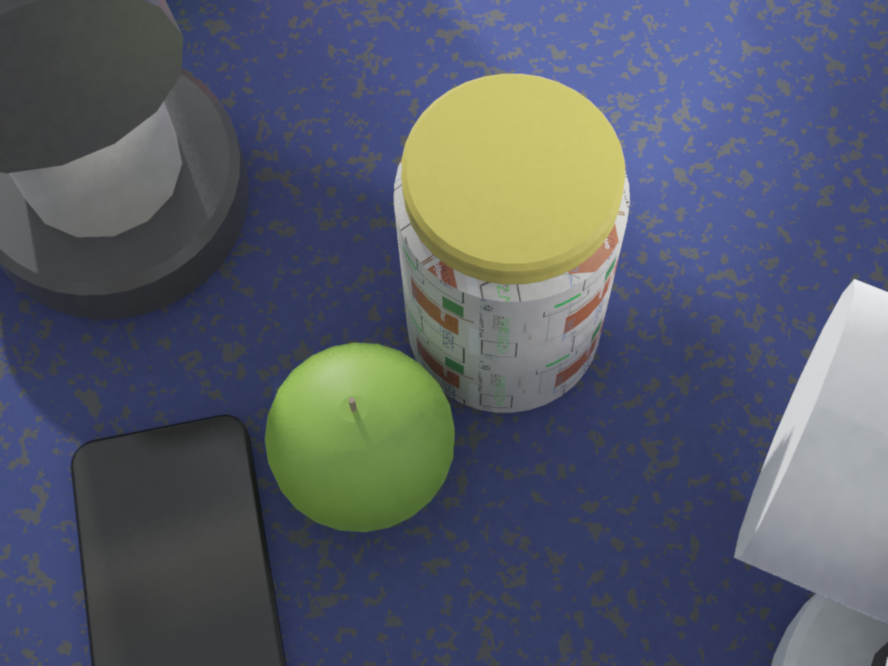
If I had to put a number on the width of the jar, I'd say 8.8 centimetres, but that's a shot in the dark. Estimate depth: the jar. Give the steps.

Actual size ~ 8.3 cm
Edge pixels: (395, 216), (615, 267)
Size in the image = sqrt((615 - 395)**2 + (267 - 216)**2) = 226 px
Focal length ~ 1390 px
Distance = focal length * actual size / size in the image = 1390 * 8.3 / 226 = 51.0 cm
